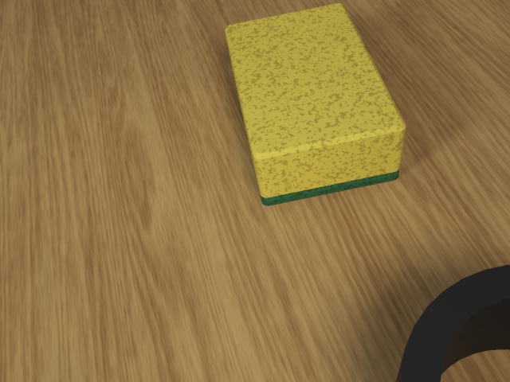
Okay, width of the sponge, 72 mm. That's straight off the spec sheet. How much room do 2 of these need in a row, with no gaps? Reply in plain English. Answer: That would be 144 mm.
